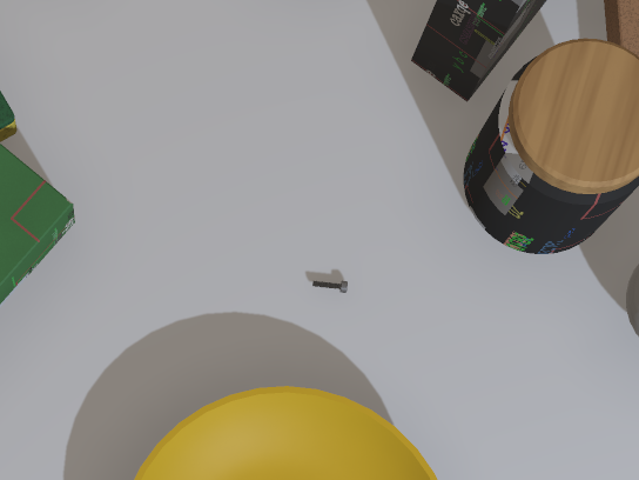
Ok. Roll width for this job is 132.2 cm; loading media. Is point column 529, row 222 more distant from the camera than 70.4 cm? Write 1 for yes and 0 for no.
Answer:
1
